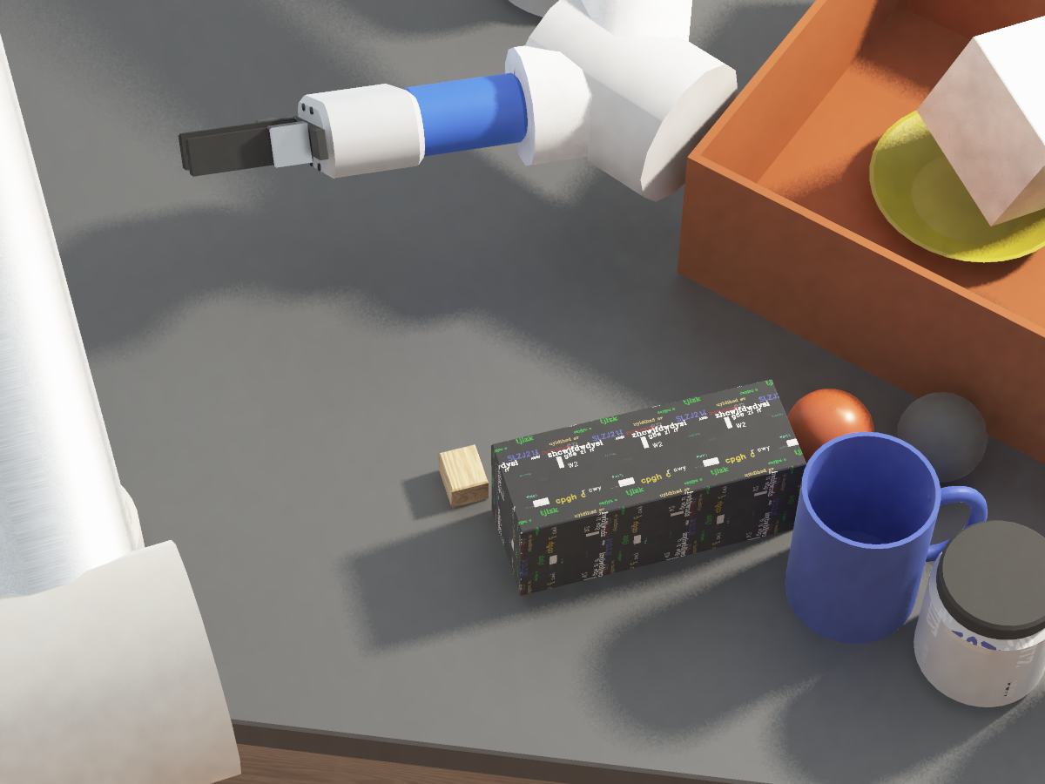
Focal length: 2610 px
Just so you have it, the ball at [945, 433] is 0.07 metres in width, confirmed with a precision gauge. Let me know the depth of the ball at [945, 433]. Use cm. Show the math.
True span = 7.0 cm (your figure)
Edges: (915, 401), (977, 464)
Span in the image = √((977 − 915)² + (464 − 401)²) = 88 px
Depth = focal length × true span / span in the image = 2610 × 7.0 / 88 = 207.6 cm
